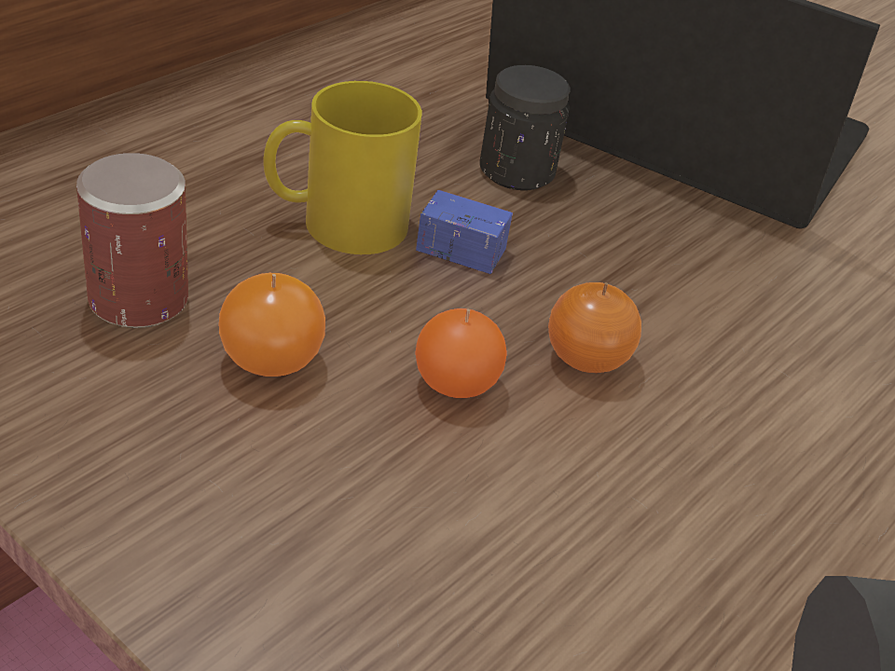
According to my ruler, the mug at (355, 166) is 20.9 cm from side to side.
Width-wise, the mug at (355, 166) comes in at 20.9 cm.
